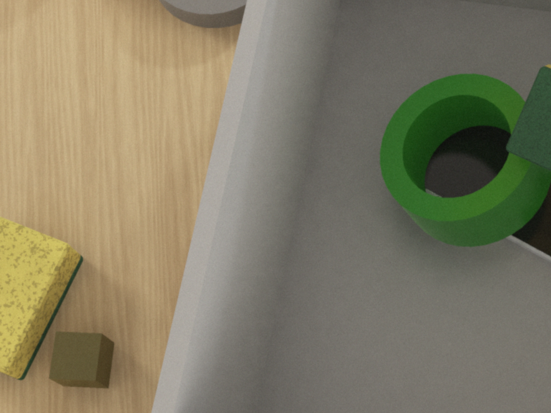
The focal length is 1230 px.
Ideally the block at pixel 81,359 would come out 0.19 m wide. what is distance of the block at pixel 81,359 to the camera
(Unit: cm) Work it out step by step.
Real size ≈ 4.0 cm
Edges: (52, 355), (111, 363)
Apparent size = √((111 - 52)² + (363 - 355)²) = 60 px
Depth = focal length × real size / apparent size = 1230 × 4.0 / 60 = 82.0 cm
